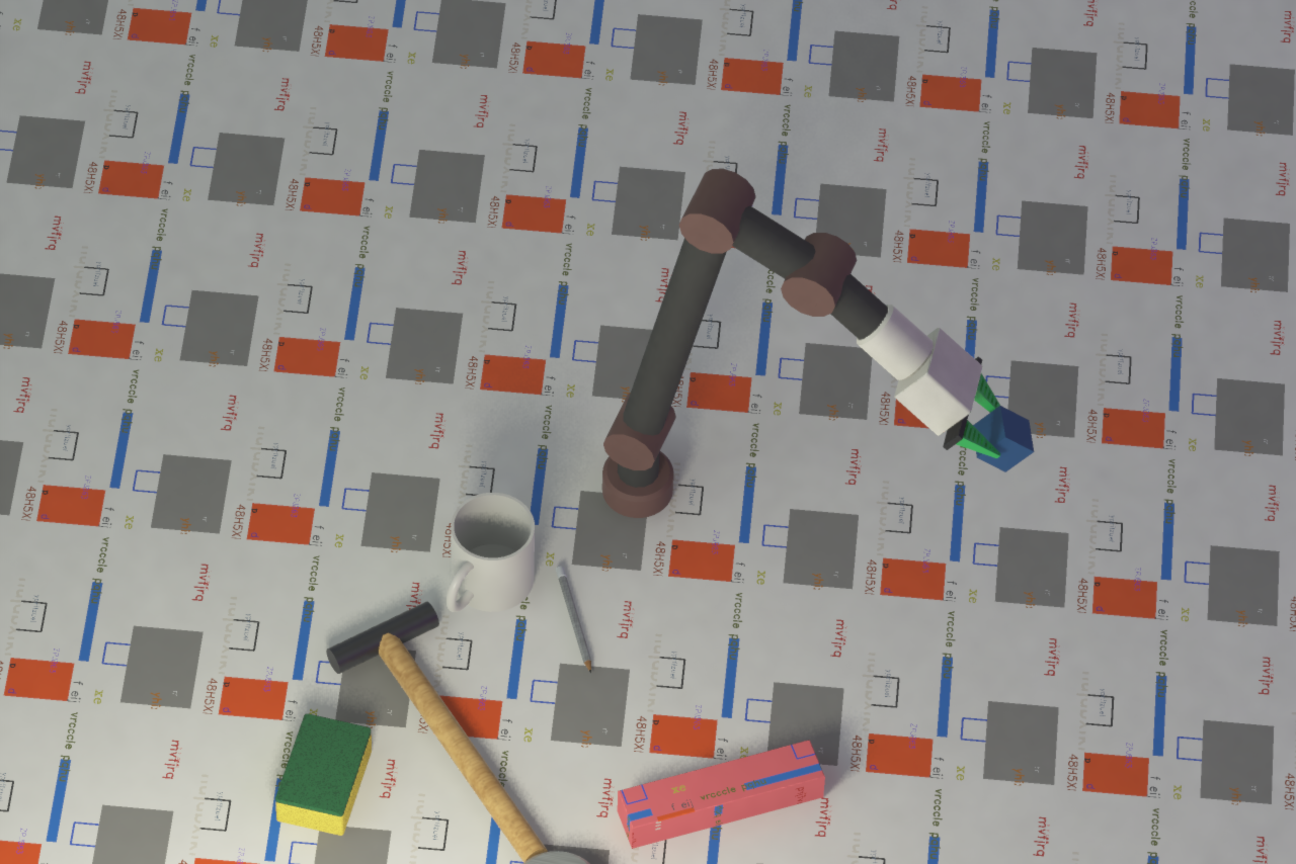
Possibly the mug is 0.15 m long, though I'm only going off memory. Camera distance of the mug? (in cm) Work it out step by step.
Physical size ~ 11.5 cm
Opposite edges: (490, 493), (490, 611)
Size in pixels = 611 - 493 = 118 px
Focal length ~ 5850 px
Depth = focal length * physical size / size in pixels = 5850 * 11.5 / 118 = 570.1 cm
